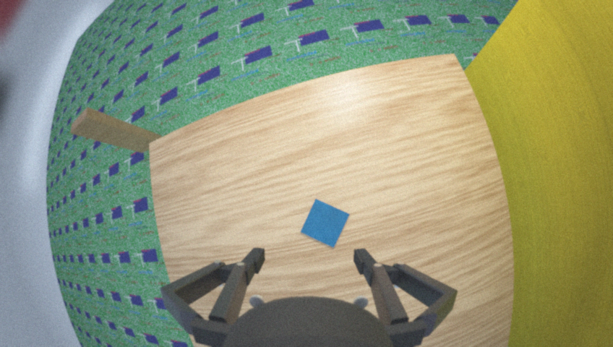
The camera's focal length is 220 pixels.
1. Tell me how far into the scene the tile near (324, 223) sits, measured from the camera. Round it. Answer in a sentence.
I'd estimate 39 cm.
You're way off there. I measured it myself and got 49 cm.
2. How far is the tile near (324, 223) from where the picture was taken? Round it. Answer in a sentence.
The answer is 49 cm.
